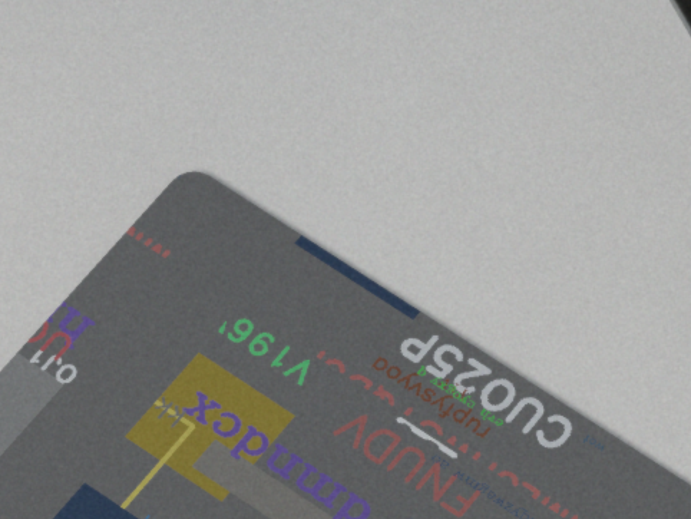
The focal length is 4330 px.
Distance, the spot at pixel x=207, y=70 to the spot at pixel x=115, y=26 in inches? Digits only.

0.5

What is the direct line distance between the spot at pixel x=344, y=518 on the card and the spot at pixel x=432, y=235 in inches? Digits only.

1.6

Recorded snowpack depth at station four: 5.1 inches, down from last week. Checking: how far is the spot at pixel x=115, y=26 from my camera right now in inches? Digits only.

21.3

